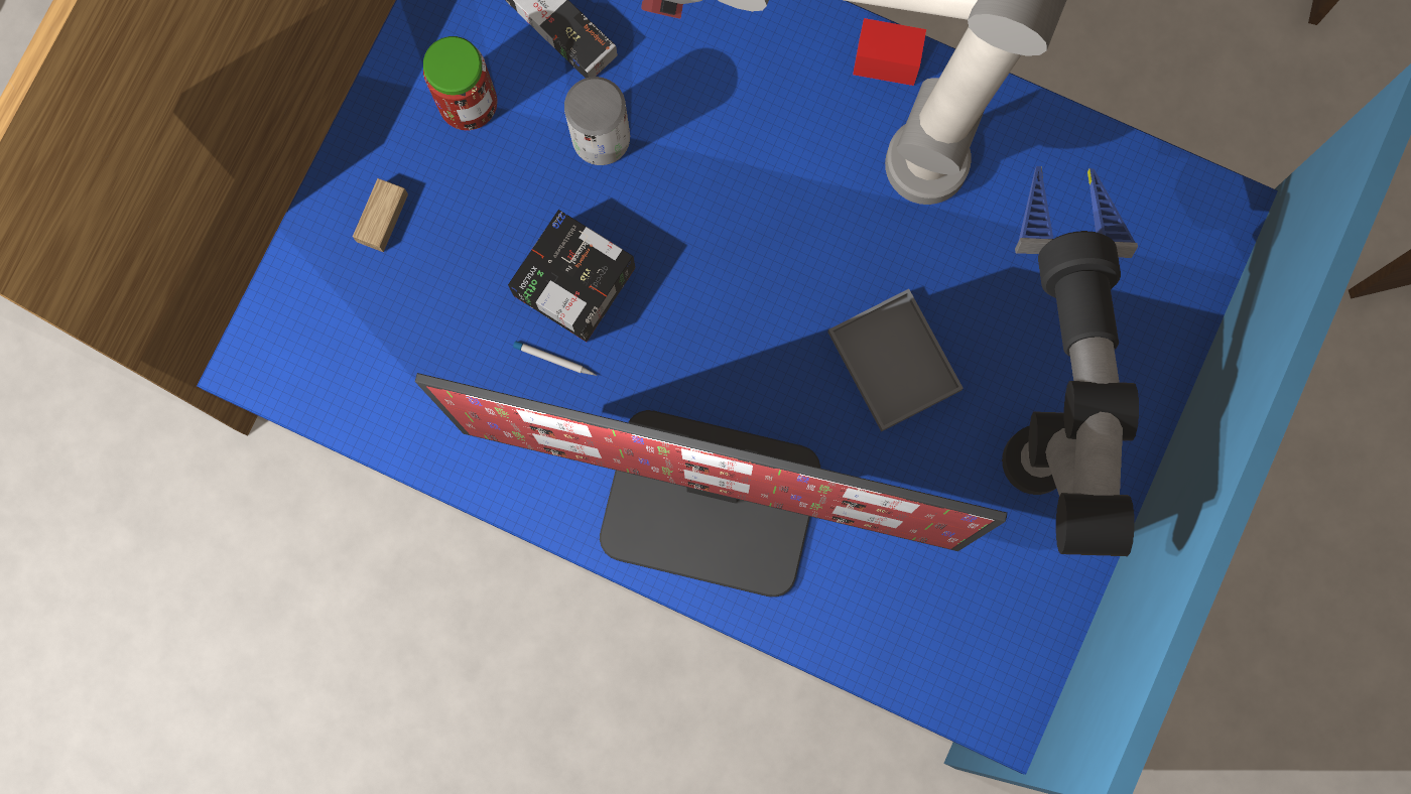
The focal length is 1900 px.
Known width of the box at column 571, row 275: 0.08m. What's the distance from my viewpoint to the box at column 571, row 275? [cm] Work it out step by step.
Real size: about 8.0 cm (your figure)
Opposite edges: (532, 249), (613, 302)
Size in pixels = sqrt((613 - 532)^2 + (302 - 249)^2) = 97 px
Depth = focal length * real size / size in pixels = 1900 * 8.0 / 97 = 156.7 cm
